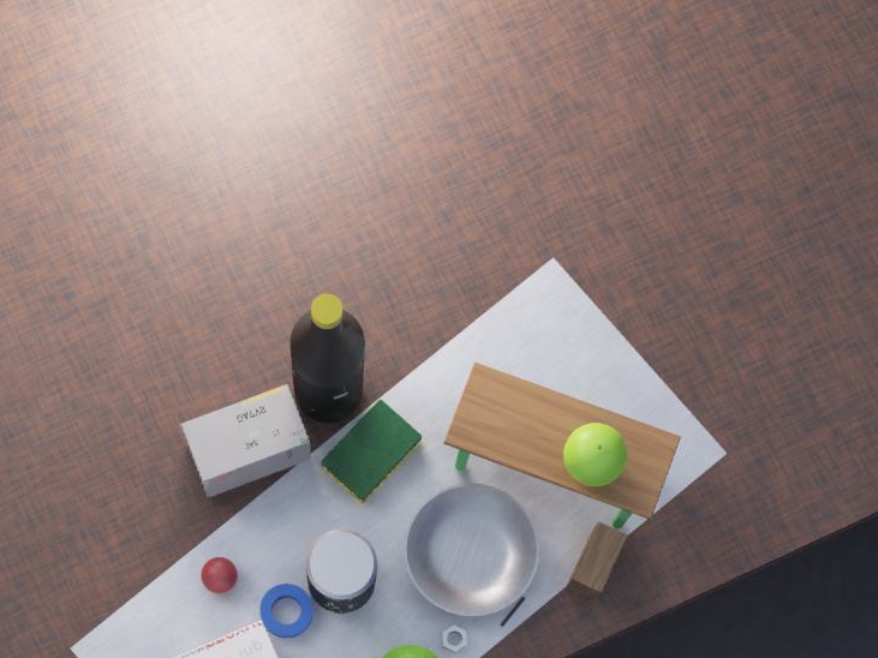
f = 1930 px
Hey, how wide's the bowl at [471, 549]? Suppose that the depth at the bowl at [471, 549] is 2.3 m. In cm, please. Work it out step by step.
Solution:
Depth = 230.0 cm (your figure)
Edge pixels: (424, 596), (518, 503)
Size in pixels = √((518 − 424)² + (596 − 503)²) = 132 px
Real size = depth × size in pixels / focal length = 230.0 × 132 / 1930 = 15.7 cm
